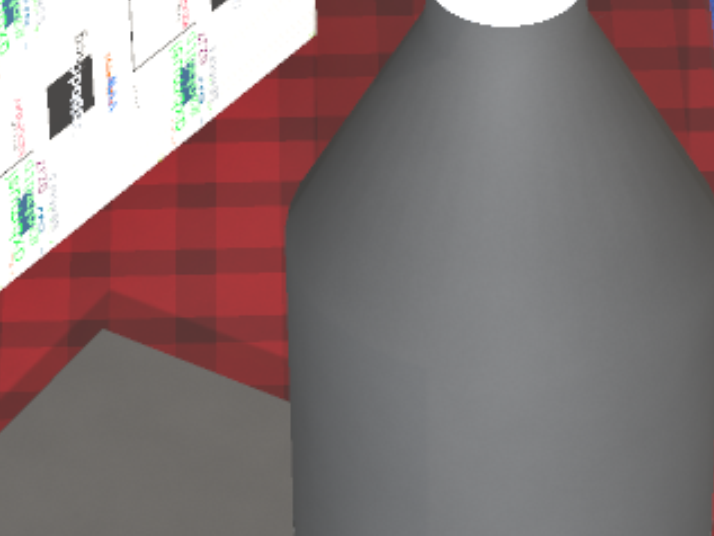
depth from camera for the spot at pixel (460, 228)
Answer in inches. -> 38.6
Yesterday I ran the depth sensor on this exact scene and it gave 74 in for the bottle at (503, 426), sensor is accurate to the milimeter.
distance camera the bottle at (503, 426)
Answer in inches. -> 74
